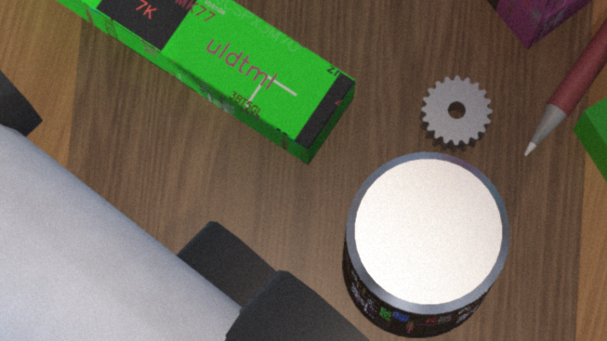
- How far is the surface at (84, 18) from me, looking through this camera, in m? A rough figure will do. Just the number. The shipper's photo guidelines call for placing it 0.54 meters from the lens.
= 1.14
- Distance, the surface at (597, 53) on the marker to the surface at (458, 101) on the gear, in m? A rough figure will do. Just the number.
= 0.08
